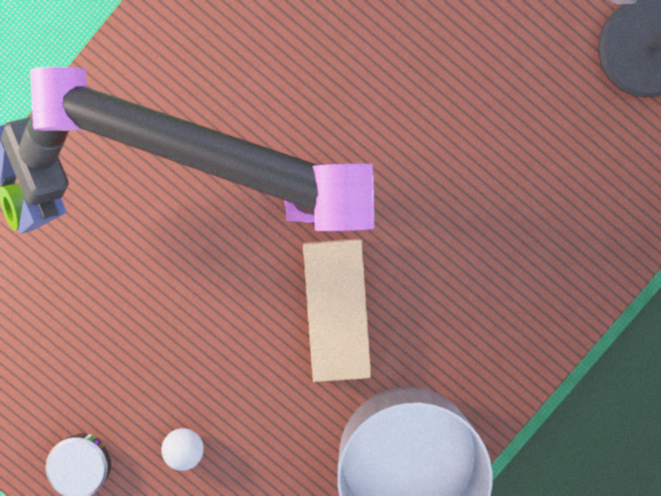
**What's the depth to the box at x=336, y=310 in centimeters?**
roughly 126.9 cm

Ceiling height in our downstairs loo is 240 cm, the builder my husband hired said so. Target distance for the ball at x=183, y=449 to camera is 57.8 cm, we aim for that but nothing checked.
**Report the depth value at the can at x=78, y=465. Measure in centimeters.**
roughly 128.8 cm

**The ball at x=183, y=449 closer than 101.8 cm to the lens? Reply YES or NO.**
NO

